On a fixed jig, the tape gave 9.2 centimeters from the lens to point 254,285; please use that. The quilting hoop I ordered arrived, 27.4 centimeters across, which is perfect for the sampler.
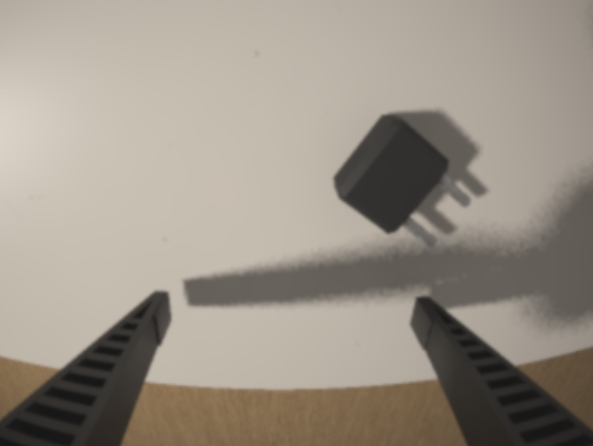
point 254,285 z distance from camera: 9.2 centimeters
